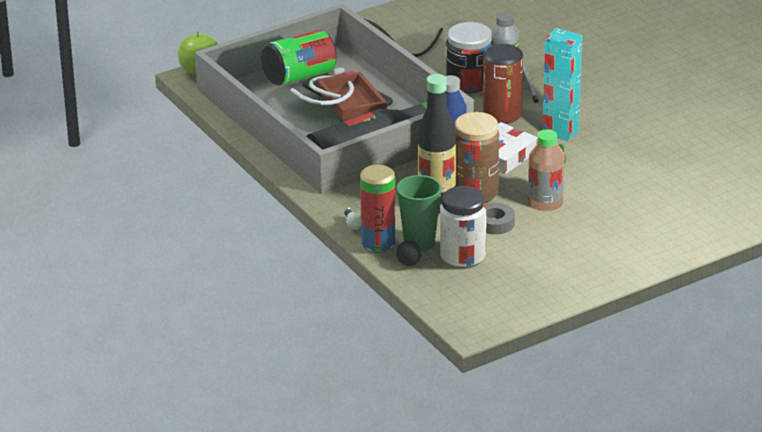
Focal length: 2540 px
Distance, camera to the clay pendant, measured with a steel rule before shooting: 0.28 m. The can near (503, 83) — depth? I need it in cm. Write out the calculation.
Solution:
Physical span ≈ 13.2 cm
Edge pixels: (502, 122), (503, 44)
Span in pixels = √((503 - 502)² + (122 - 44)²) = 78 px
Depth = focal length · physical span / span in pixels = 2540 · 13.2 / 78 = 429.8 cm
